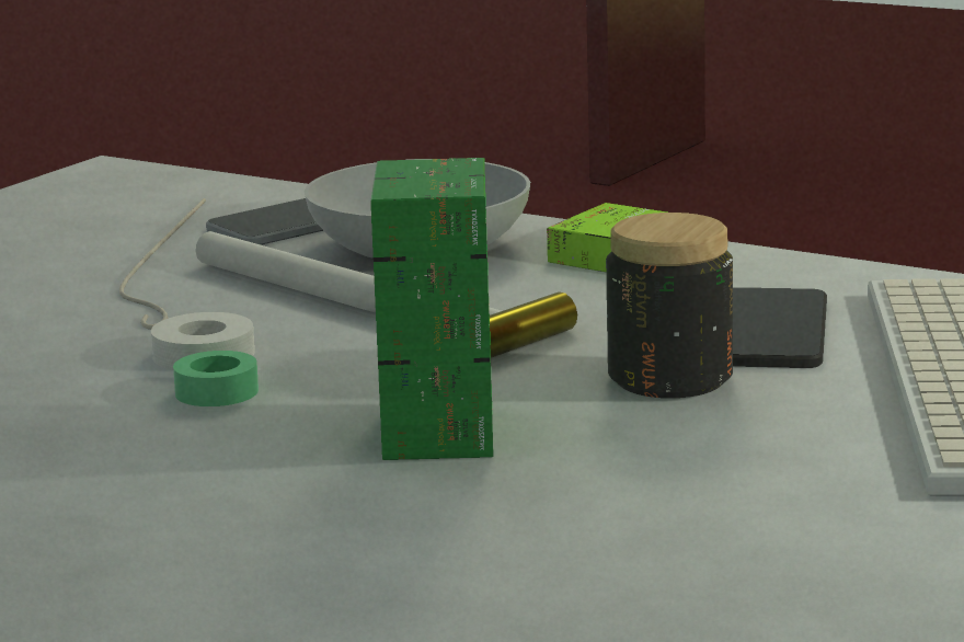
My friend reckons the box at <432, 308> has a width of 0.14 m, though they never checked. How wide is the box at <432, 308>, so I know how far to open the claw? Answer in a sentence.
The box at <432, 308> has a width of 0.06 m.
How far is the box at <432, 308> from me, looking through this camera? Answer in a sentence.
The box at <432, 308> is at a depth of 1.35 m.
